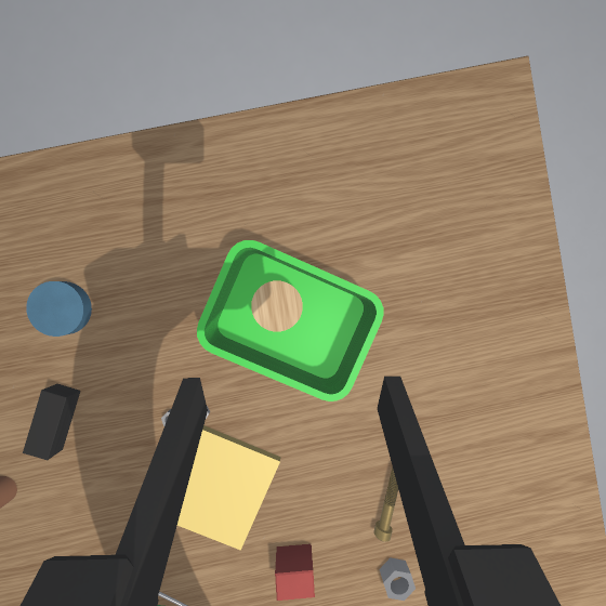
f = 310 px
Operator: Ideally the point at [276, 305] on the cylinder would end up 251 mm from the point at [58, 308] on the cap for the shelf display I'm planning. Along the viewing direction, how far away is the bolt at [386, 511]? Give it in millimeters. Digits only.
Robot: 346
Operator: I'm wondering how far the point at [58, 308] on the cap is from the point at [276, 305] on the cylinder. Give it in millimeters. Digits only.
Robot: 225
